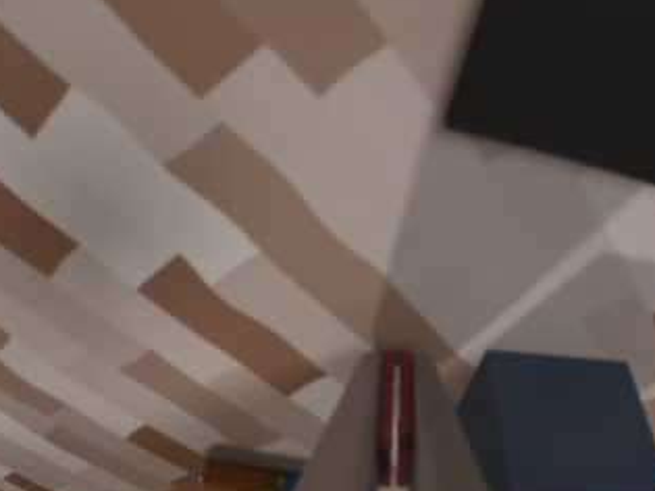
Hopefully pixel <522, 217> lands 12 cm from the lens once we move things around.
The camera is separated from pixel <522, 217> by 9 cm.
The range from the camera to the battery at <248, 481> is 14 cm.
